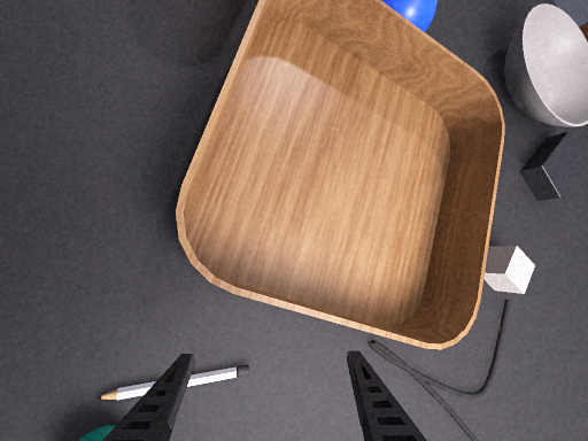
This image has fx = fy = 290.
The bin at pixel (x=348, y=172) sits 27.8 centimeters from the camera.
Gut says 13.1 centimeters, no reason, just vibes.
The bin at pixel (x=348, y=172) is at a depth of 27.8 centimeters.
